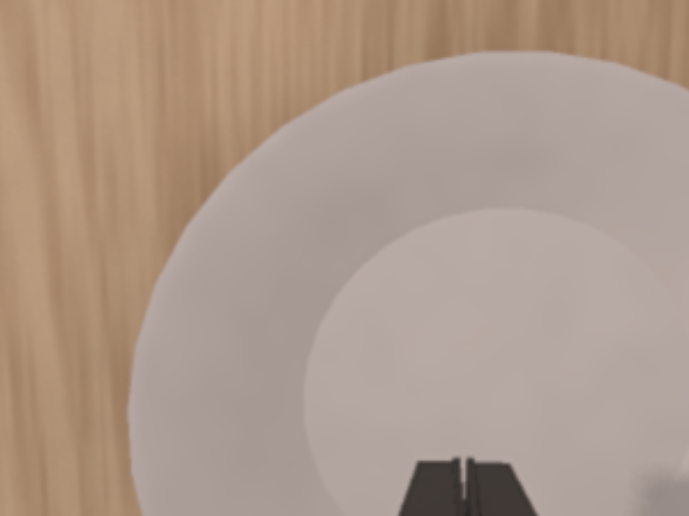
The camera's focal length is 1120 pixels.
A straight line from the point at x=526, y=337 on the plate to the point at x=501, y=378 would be 0.4 in long.
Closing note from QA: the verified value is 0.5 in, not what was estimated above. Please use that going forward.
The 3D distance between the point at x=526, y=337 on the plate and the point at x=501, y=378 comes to 0.5 in.
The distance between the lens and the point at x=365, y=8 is 10.7 in.
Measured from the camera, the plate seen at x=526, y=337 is 11.2 in away.
